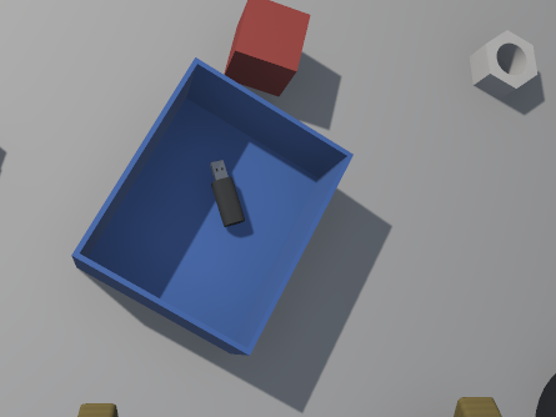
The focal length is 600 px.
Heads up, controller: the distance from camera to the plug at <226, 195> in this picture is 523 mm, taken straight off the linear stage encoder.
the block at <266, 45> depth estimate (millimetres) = 524
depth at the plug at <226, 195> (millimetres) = 523
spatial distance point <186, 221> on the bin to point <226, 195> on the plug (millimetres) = 42
